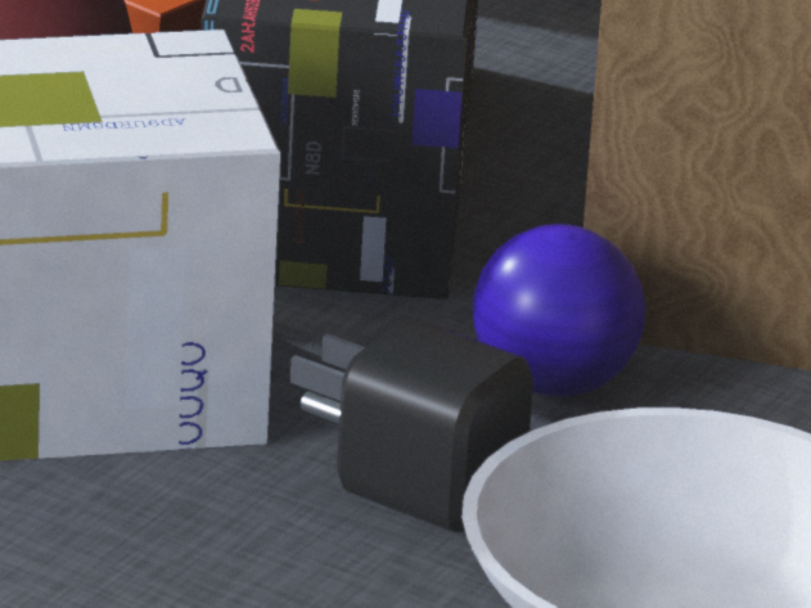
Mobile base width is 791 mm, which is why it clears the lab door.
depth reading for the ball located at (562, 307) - 966 mm
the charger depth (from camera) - 921 mm
